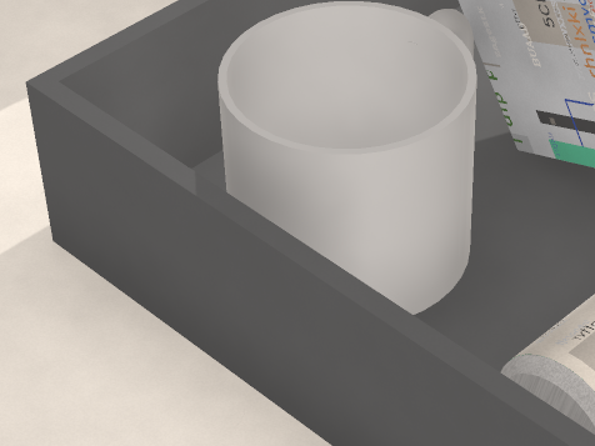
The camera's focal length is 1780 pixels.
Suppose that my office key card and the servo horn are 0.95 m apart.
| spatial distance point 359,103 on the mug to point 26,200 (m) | 0.137 |
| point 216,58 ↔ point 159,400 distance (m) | 0.145 |
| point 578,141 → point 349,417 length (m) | 0.157 |
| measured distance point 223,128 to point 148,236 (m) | 0.046 |
